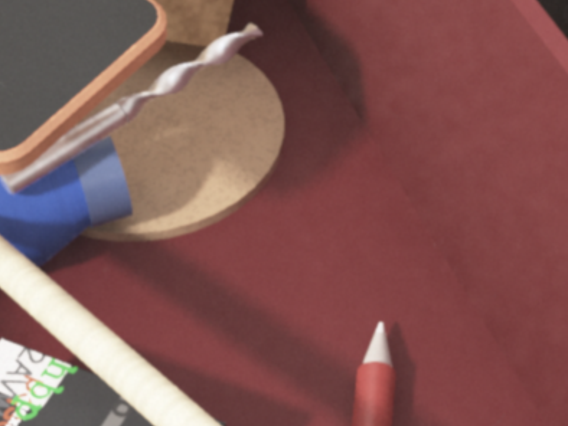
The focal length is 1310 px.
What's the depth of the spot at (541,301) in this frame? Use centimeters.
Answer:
Estimated at 34.7 centimeters.
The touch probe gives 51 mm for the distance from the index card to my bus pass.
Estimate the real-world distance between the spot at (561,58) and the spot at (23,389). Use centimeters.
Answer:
The distance is about 16.4 centimeters.
